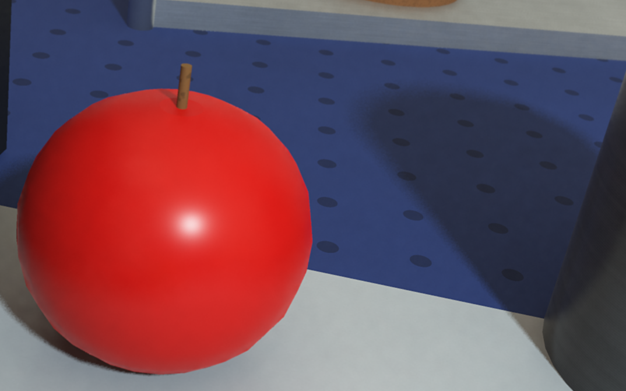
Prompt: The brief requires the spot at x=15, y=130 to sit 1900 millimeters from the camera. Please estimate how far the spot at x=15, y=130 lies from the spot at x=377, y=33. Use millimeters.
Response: About 207 millimeters.

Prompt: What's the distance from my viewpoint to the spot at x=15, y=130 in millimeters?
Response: About 351 millimeters.

